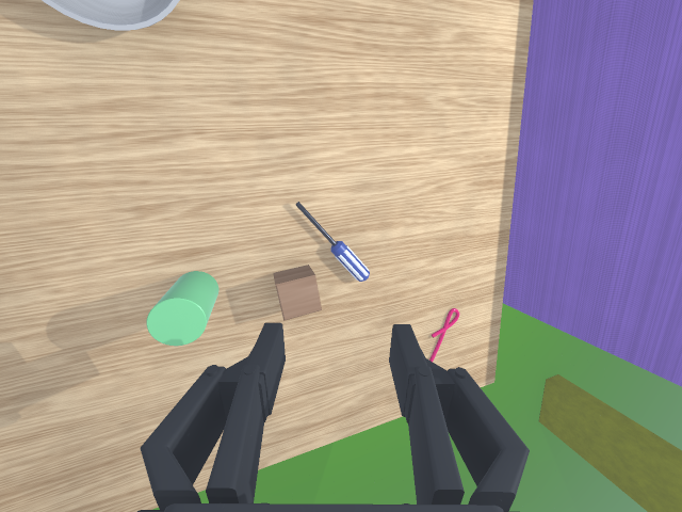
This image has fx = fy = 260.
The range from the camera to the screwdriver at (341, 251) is 10.4 inches.
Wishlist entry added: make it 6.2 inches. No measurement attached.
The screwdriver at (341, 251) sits 10.4 inches from the camera.
